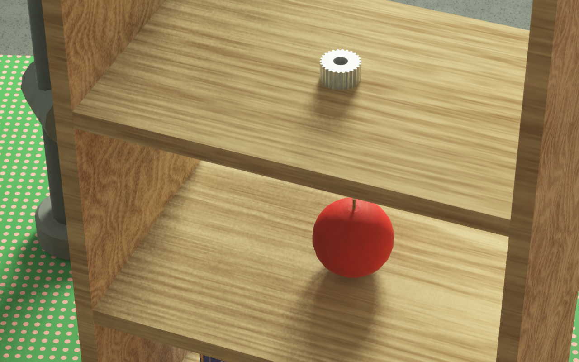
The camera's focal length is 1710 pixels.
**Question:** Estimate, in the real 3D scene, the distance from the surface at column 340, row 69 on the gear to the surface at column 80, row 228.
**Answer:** 247 millimeters

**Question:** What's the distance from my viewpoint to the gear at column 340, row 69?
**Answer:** 1306 millimeters

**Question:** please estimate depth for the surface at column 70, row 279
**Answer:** 1778 millimeters

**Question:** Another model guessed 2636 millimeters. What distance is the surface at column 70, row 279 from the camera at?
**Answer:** 1778 millimeters

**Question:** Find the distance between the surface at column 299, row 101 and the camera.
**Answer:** 1302 millimeters

